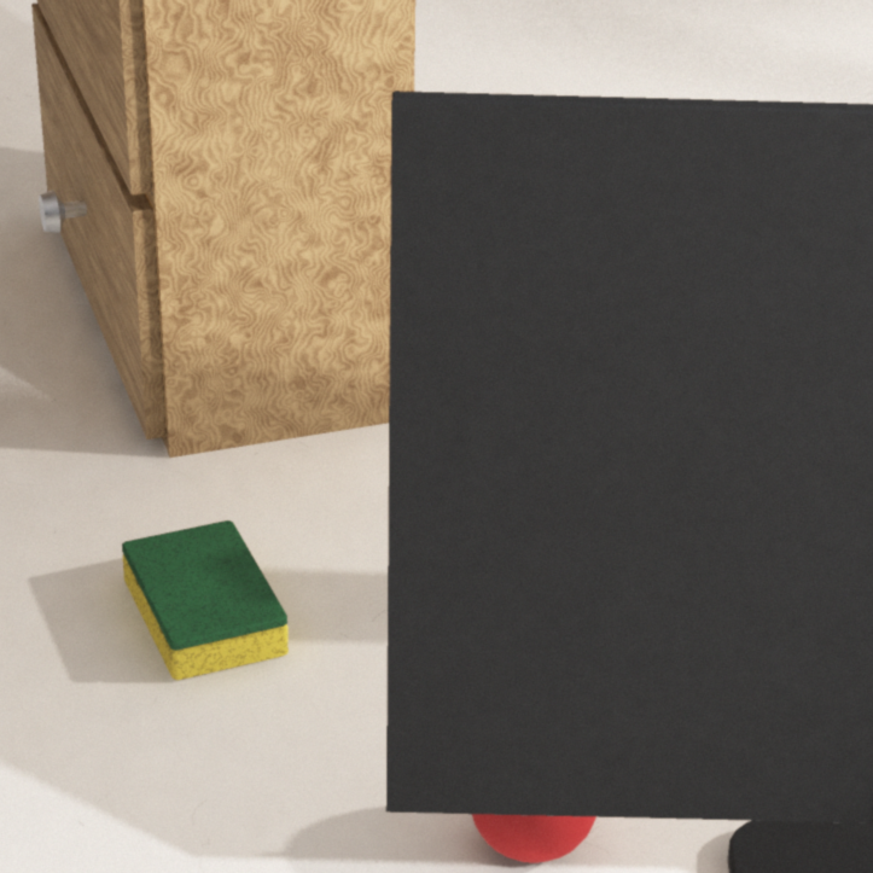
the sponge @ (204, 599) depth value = 1.21 m
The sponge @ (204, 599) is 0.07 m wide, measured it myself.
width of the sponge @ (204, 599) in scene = 0.07 m
